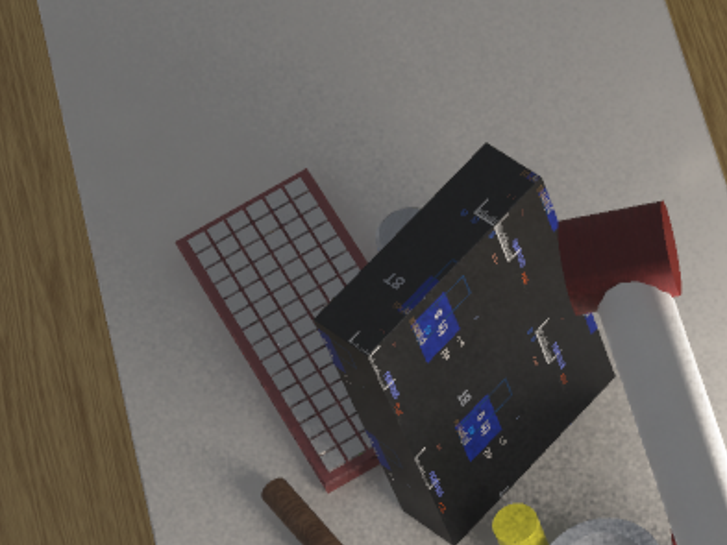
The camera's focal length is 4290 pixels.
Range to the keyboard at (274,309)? Somewhere near 361 centimeters.
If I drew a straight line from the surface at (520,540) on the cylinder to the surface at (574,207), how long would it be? They're about 36 centimeters apart.
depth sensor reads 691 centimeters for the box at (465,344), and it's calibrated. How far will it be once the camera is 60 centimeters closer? Going by the figure you gave, it's 631 centimeters.
